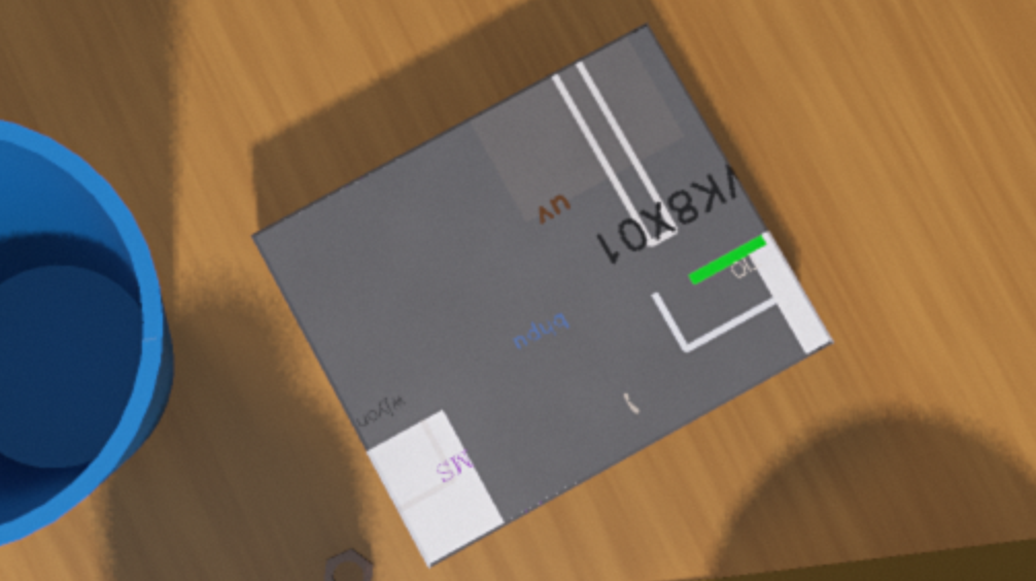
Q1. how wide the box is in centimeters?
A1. 8.9 centimeters

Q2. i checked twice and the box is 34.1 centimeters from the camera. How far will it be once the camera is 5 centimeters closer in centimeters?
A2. 29.1 centimeters

